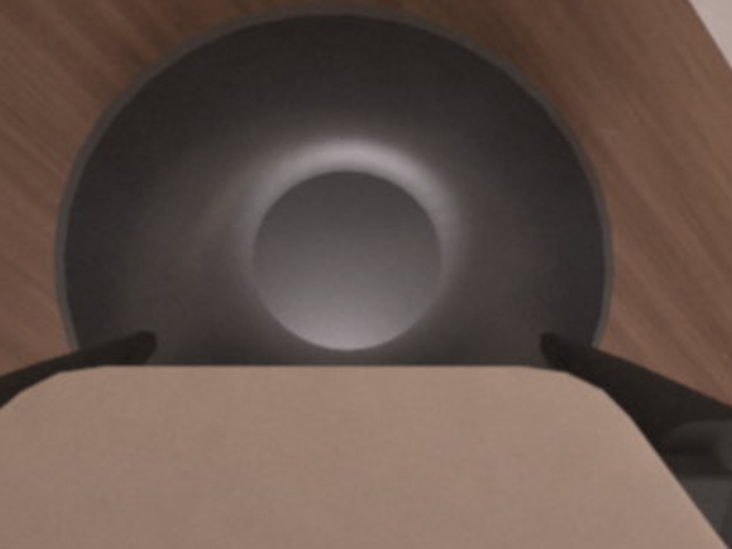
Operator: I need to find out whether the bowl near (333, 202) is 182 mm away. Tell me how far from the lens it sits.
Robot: 201 mm
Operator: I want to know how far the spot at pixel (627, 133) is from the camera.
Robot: 196 mm
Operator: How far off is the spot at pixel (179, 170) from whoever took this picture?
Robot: 179 mm
